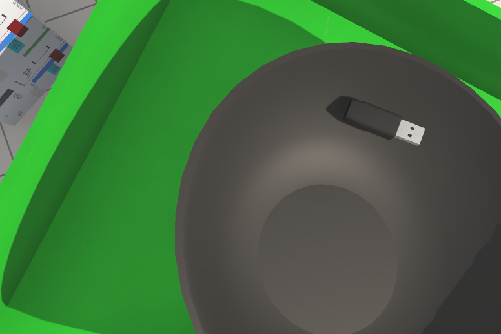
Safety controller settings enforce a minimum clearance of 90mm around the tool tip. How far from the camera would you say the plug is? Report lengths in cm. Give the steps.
True span ≈ 3.7 cm
Edge pixels: (346, 109), (421, 138)
Span in the image = sqrt((421 - 346)^2 + (138 - 109)^2) = 80 px
Focal length ≈ 810 px
Depth = focal length * true span / span in the image = 810 * 3.7 / 80 = 37.5 cm
